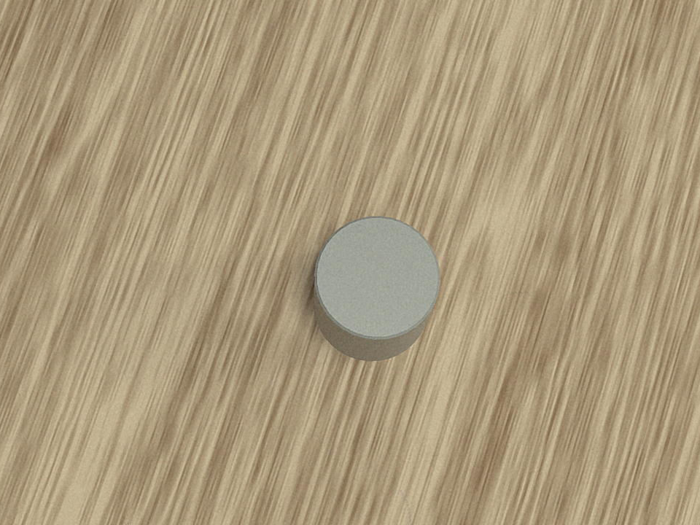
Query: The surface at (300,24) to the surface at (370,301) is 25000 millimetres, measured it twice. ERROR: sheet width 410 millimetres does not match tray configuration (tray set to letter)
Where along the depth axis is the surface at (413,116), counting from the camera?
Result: 450 millimetres
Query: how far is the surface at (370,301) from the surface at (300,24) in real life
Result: That 25000 millimetres doesn't fit this picture. I'd estimate 96 millimetres.
